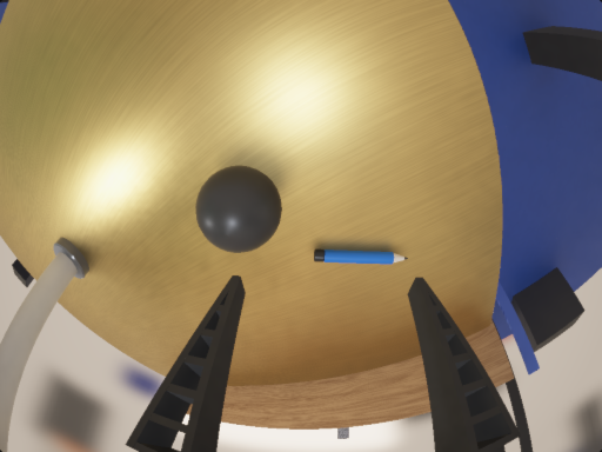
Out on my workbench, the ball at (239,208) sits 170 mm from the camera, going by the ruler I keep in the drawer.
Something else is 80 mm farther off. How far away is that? It works out to 250 mm.
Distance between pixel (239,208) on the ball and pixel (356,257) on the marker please 161 mm
